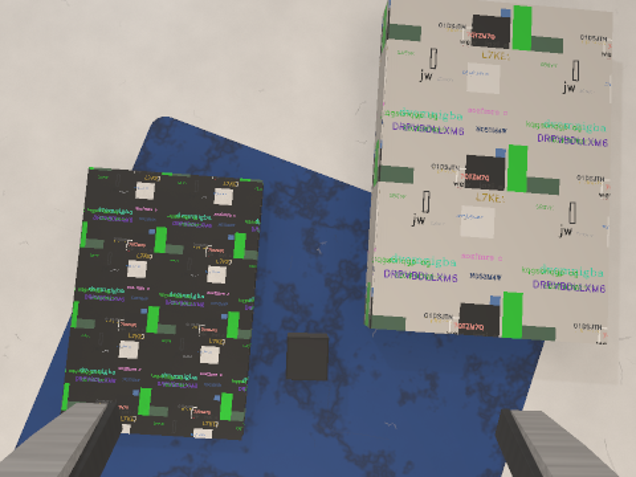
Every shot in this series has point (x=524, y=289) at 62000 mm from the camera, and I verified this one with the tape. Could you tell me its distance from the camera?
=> That 62000 mm doesn't fit this picture. I'd estimate 312 mm.
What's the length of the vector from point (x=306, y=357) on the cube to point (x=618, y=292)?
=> 236 mm.
